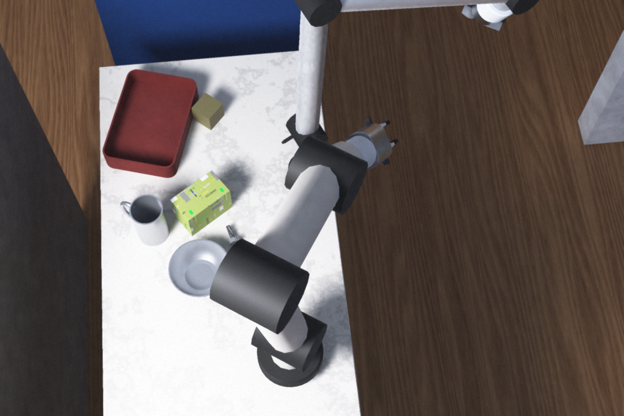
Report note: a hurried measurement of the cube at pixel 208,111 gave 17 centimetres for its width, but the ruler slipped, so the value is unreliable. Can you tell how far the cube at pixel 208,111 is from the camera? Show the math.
Physical span: about 6.8 cm
Edge pixels: (196, 103), (220, 119)
Span in pixels = sqrt((220 - 196)^2 + (119 - 103)^2) = 29 px
Focal length: about 970 px
Distance = focal length * physical span / span in pixels = 970 * 6.8 / 29 = 227.4 cm
